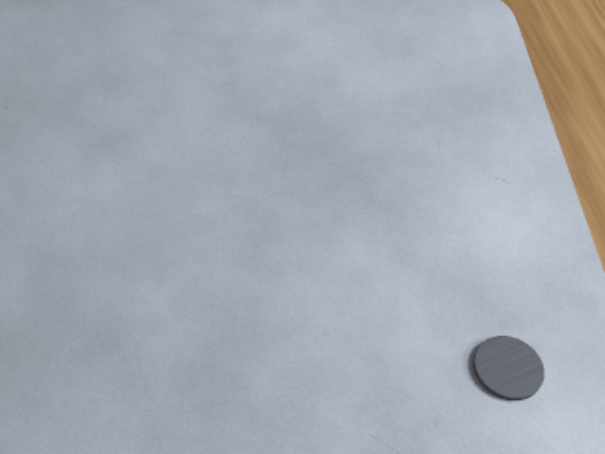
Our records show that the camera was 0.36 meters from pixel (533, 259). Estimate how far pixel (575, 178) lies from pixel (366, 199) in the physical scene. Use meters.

0.09

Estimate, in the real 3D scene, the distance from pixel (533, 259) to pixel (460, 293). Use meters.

0.03

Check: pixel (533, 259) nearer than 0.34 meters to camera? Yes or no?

no

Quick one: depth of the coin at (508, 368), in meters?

0.33

